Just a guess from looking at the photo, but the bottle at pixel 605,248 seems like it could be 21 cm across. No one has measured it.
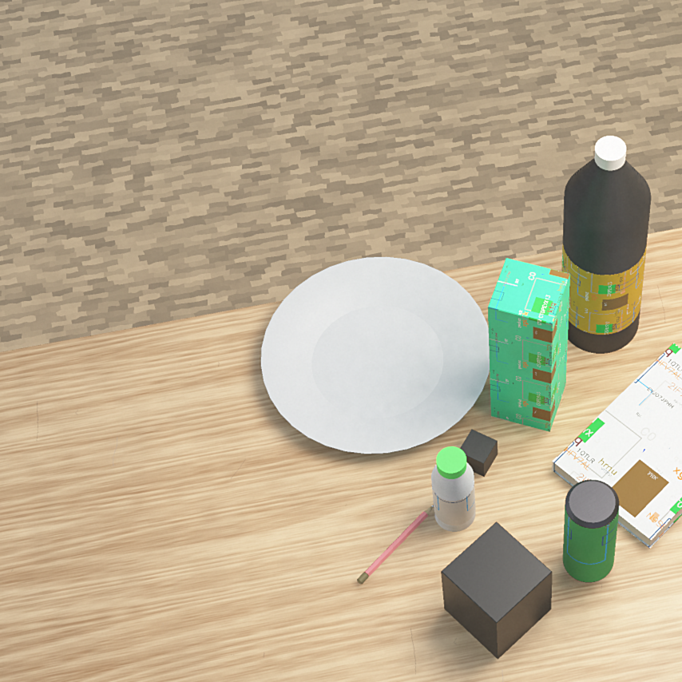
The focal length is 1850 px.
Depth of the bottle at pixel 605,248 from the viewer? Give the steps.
Actual size: about 8.6 cm
Opposite edges: (562, 243), (646, 246)
Size in the image = sqrt((646 - 562)^2 + (246 - 243)^2) = 84 px
Distance = focal length * actual size / size in the image = 1850 * 8.6 / 84 = 189.4 cm
